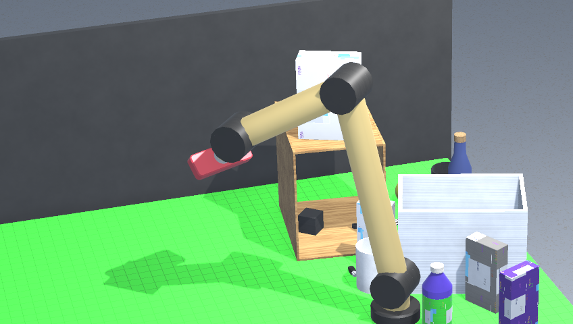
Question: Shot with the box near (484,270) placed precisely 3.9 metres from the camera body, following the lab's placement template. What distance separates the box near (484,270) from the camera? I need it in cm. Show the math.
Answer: Depth = 390.0 cm (from the question)
So the depth is 390.0 cm.
